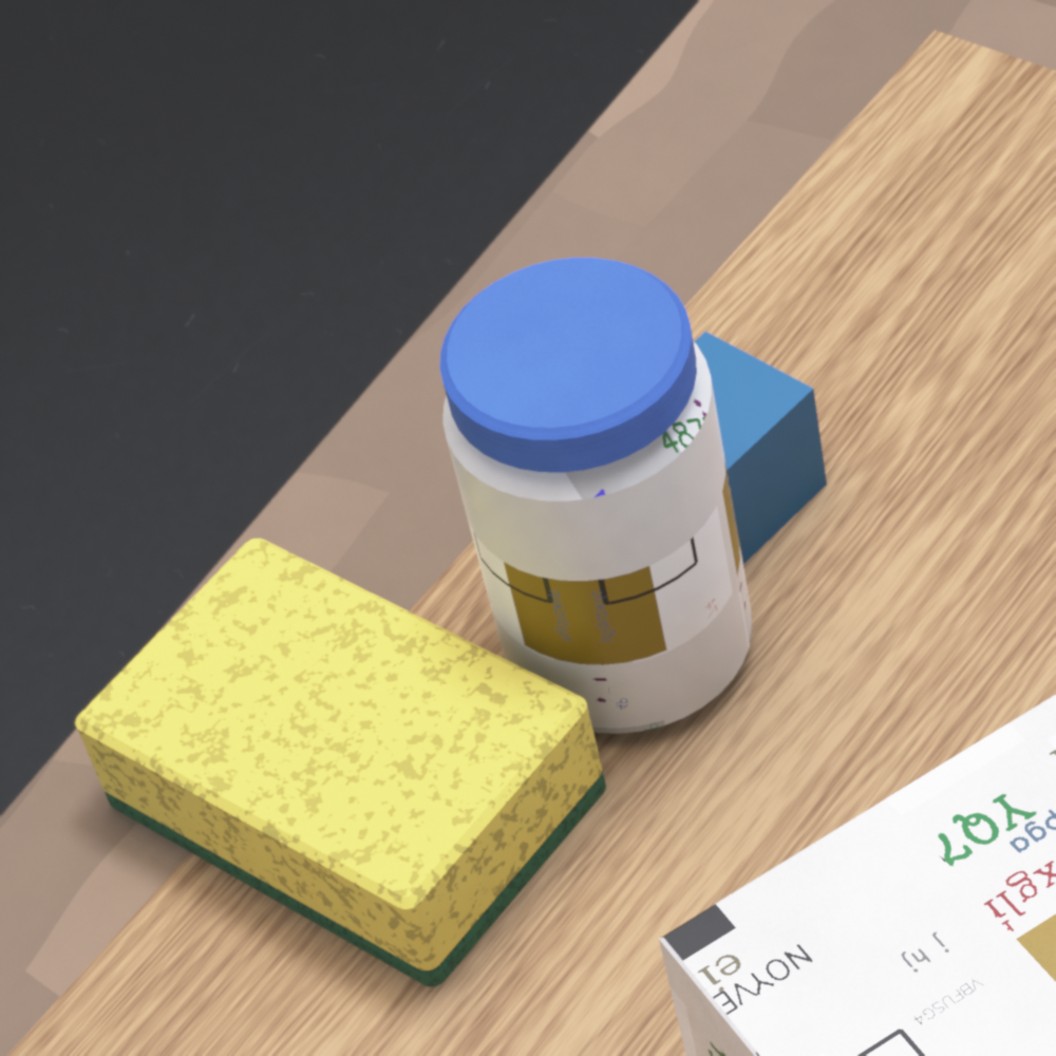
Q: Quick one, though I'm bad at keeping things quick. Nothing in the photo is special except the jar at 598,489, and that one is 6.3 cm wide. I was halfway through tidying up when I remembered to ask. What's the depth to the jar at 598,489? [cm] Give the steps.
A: Real span = 6.3 cm (given)
Edge pixels: (469, 525), (725, 465)
Span in the image = sqrt((725 - 469)^2 + (525 - 465)^2) = 263 px
Focal length: about 3250 px
Distance = focal length * real span / span in the image = 3250 * 6.3 / 263 = 77.9 cm
